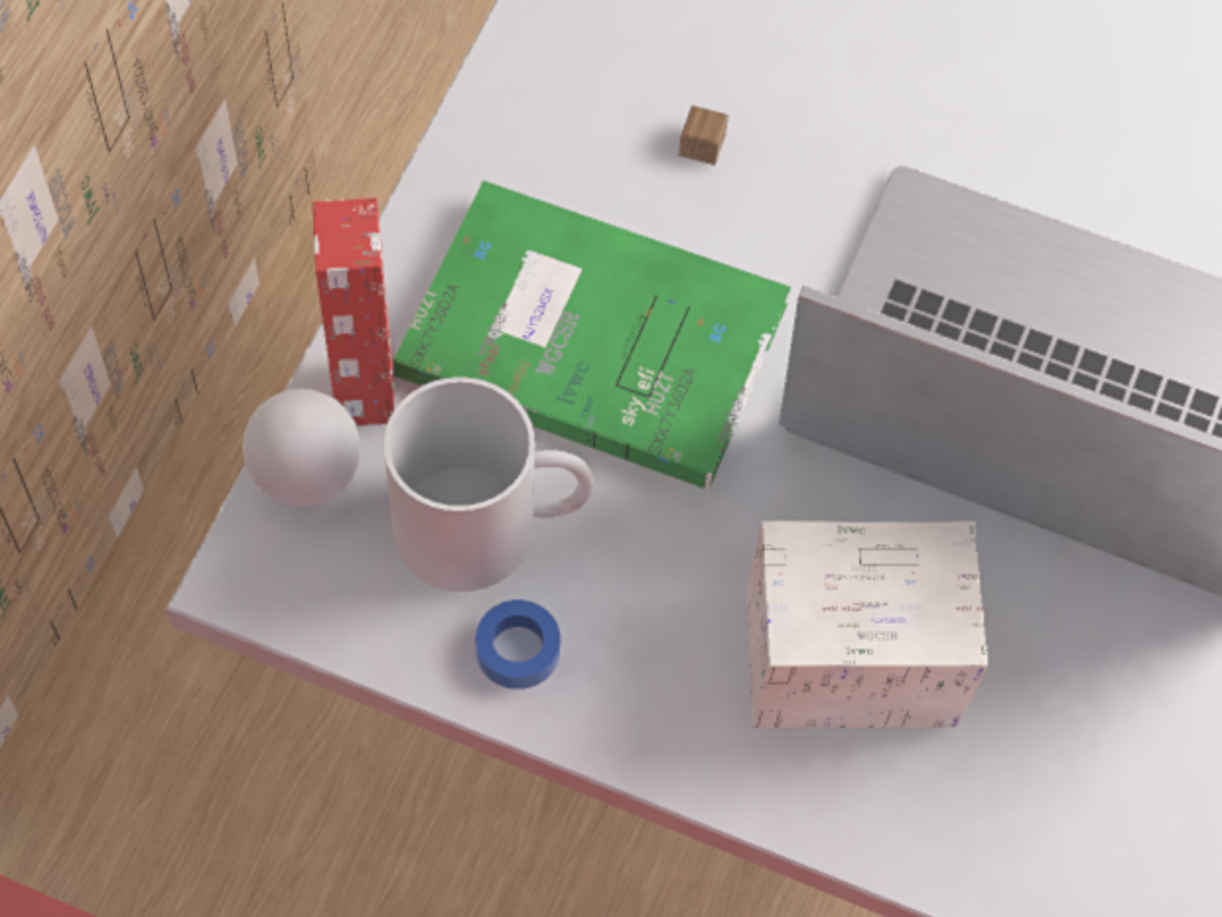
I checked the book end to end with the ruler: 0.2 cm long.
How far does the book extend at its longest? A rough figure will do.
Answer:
Roughly 0.2 m. The 0.2 cm figure must have the wrong number or unit.
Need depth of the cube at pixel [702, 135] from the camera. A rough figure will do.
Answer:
1.6 m
